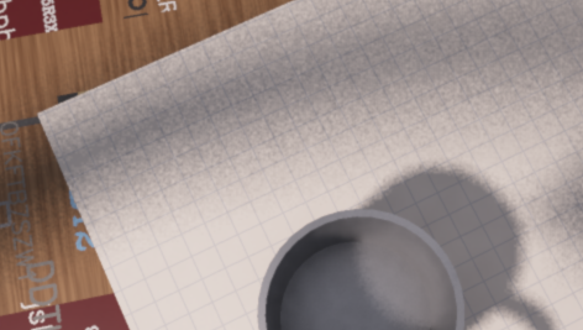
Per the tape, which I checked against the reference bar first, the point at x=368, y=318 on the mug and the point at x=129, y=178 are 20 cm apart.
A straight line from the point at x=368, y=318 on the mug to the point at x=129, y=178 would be 20 cm long.
